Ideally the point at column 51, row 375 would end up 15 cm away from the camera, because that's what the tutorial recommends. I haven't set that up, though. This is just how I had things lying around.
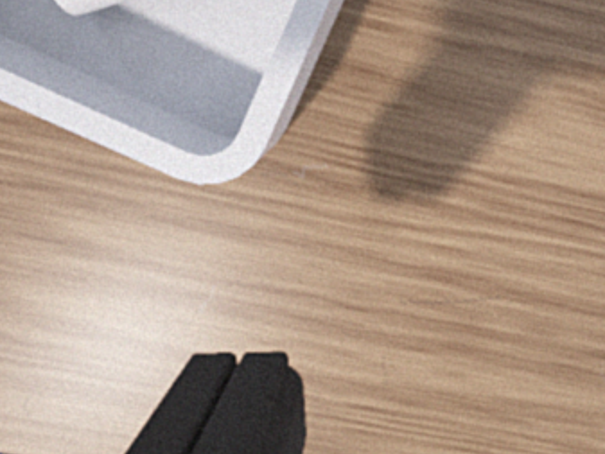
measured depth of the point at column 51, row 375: 19.2 cm
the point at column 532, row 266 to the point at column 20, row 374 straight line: 16 cm
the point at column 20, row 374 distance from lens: 19.3 cm
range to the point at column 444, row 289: 16.5 cm
